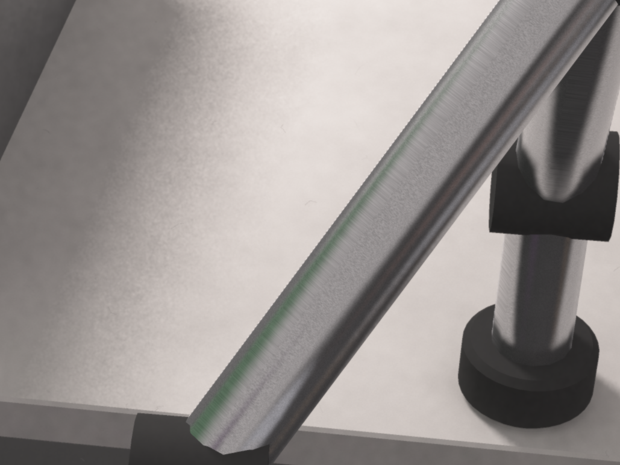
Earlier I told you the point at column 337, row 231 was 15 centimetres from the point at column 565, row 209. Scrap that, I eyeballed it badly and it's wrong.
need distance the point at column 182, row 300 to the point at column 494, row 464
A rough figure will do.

20 centimetres.

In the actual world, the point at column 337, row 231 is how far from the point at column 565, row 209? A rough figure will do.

20 centimetres.

